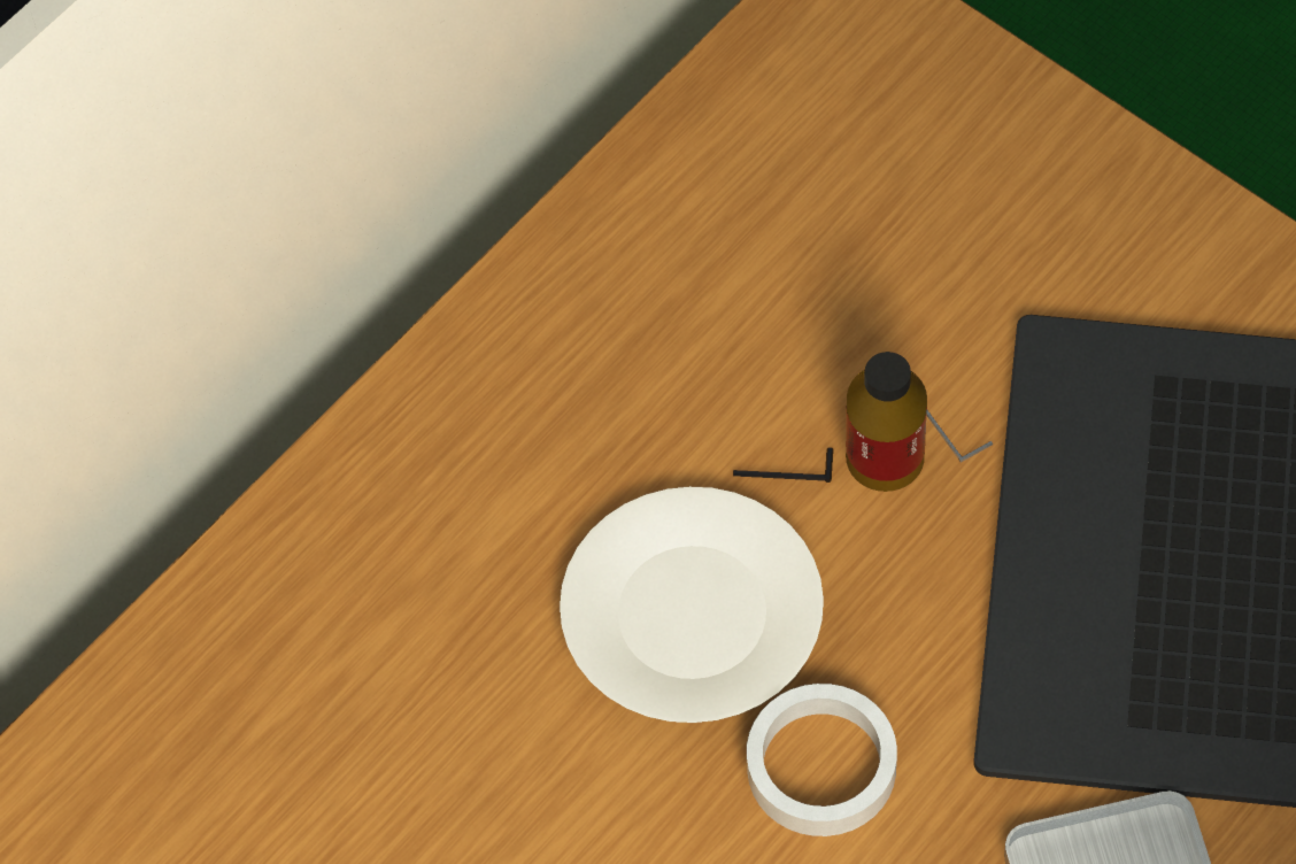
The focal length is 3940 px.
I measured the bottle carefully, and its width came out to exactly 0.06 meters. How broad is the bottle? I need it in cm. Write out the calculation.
Physical span = 6.0 cm (from the question)
No estimate is needed, so the answer is 6.0 cm.
